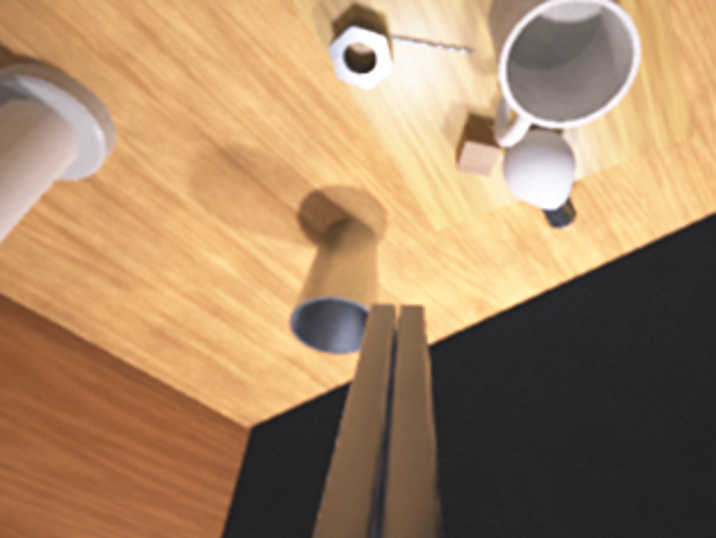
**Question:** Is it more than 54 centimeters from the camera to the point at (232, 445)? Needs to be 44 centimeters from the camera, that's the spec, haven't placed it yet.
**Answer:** Yep

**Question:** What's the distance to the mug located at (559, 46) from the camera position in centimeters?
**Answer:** 34.6 centimeters

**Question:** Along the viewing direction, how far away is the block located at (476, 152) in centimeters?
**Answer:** 39 centimeters

